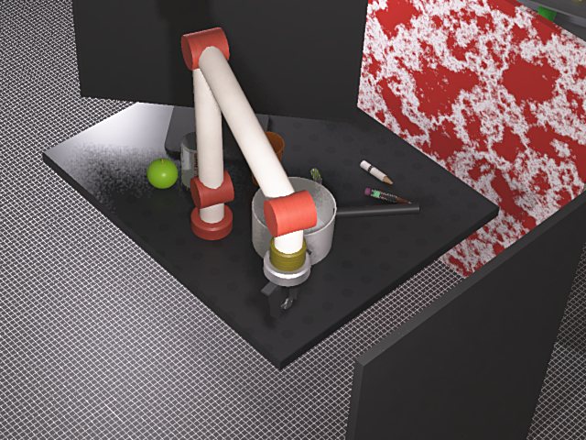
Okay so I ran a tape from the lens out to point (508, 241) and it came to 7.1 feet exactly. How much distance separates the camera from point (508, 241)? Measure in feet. Using the given value, 7.1 feet.
